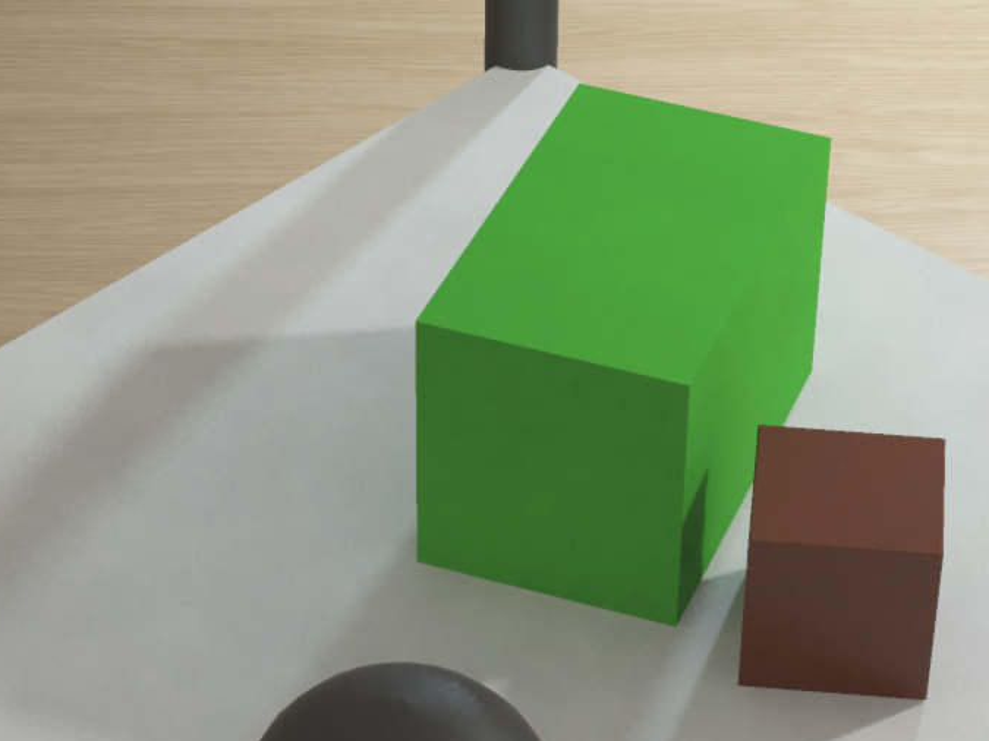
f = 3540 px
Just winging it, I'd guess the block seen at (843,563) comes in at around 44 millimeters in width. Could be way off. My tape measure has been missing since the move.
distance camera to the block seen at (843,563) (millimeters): 658
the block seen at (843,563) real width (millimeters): 36
